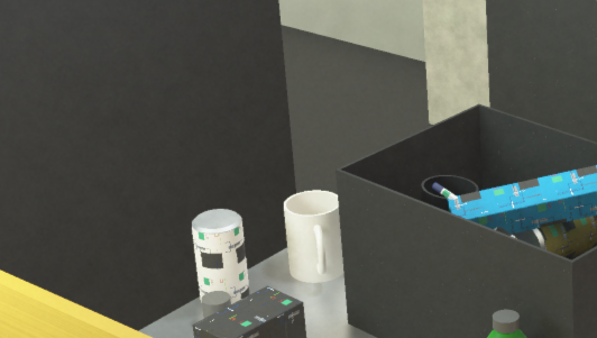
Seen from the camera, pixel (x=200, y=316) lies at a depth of 230 cm.
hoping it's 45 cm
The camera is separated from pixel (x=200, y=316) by 230 cm.
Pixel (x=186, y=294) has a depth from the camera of 266 cm.
